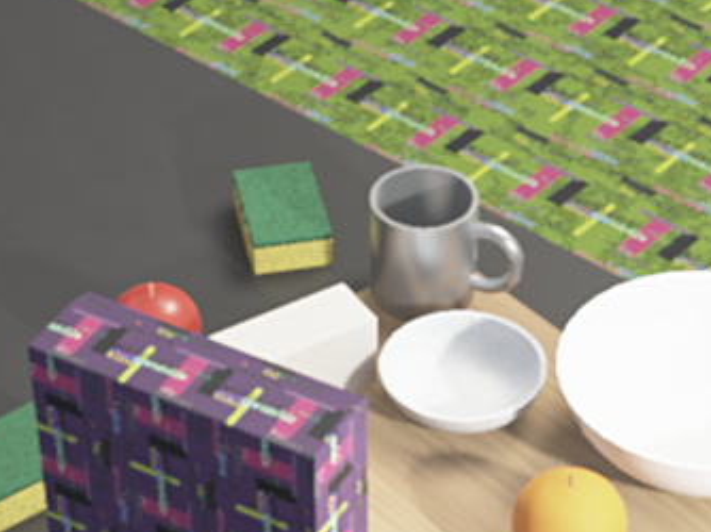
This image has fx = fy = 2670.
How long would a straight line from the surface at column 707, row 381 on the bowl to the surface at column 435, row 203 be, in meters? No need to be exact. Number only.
0.2
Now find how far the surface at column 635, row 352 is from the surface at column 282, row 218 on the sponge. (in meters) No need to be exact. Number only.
0.3
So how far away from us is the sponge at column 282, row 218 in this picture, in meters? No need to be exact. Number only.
1.9
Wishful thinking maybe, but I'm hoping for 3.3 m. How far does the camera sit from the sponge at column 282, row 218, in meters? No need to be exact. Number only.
1.9
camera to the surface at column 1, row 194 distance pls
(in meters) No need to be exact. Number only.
1.9
